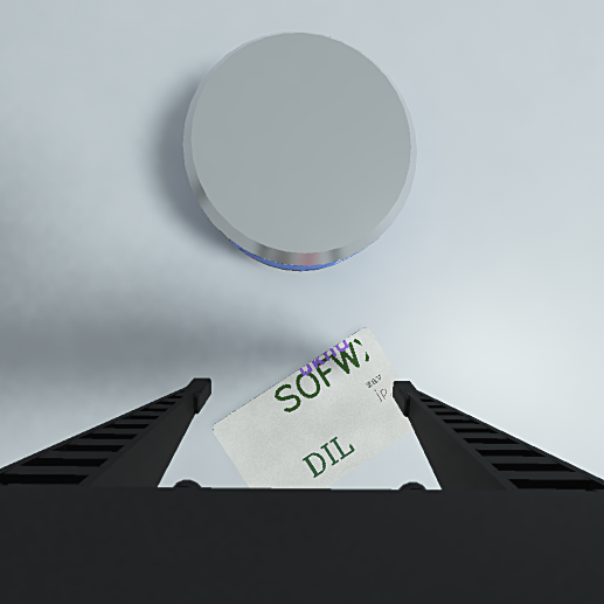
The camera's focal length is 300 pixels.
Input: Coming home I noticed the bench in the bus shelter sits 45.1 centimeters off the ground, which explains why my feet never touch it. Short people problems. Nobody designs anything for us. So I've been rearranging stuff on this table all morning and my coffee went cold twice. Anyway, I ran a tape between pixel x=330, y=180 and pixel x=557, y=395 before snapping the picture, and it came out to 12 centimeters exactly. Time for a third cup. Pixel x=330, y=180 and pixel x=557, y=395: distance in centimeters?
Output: According to the information above, 12 centimeters.
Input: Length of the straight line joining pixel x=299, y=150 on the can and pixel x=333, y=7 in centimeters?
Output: I get 7.2 centimeters.
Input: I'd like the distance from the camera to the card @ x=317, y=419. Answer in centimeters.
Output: 10.9 centimeters.
